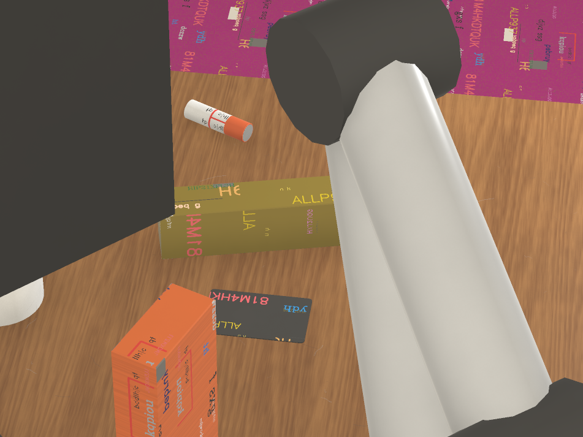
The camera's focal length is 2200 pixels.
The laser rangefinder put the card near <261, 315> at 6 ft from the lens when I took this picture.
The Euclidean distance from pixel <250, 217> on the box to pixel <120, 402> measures 1 ft.
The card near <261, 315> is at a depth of 6 ft.
